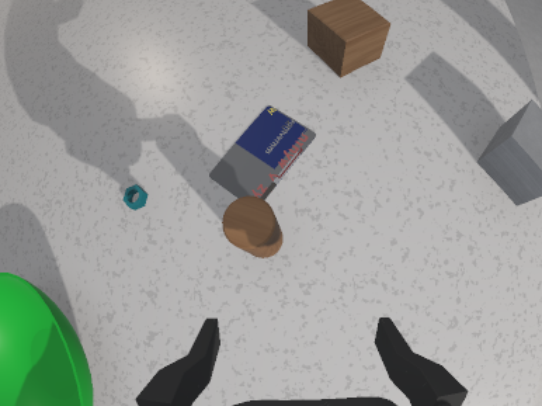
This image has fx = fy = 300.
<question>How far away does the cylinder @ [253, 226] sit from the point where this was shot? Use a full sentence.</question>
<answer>The cylinder @ [253, 226] has a depth from the camera of 17.3 cm.</answer>
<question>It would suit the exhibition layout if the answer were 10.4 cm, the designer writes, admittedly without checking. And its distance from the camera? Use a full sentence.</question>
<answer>The range from the camera to the cylinder @ [253, 226] is 17.3 cm.</answer>
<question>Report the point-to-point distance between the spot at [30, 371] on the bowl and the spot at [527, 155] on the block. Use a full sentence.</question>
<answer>The 3D distance between the spot at [30, 371] on the bowl and the spot at [527, 155] on the block comes to 52.6 cm.</answer>
